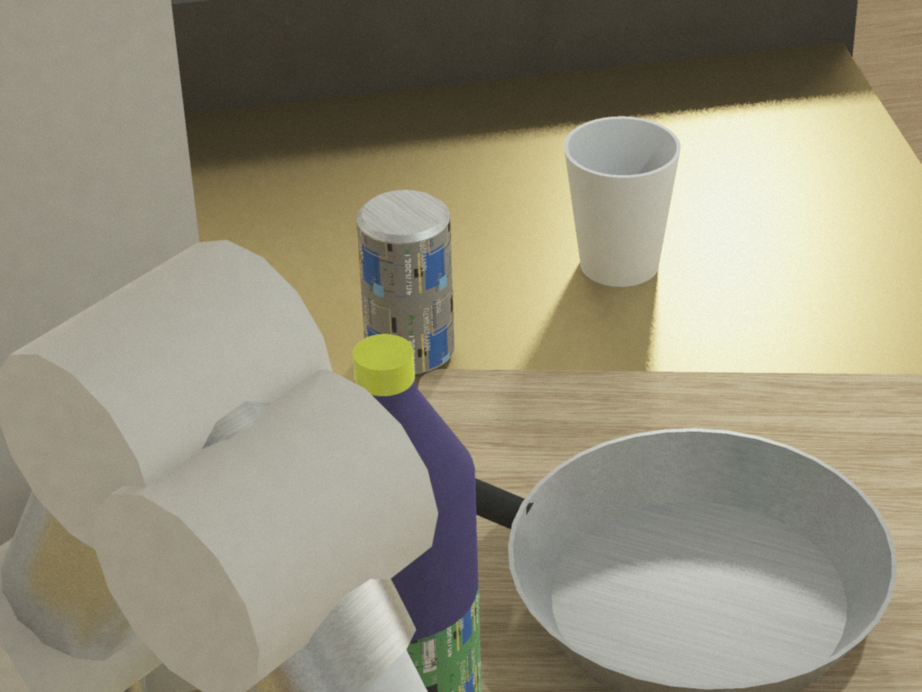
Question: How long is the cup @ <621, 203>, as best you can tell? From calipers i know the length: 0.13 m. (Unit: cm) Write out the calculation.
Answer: Actual span = 13.0 cm, as given
Answer: 13.0 cm
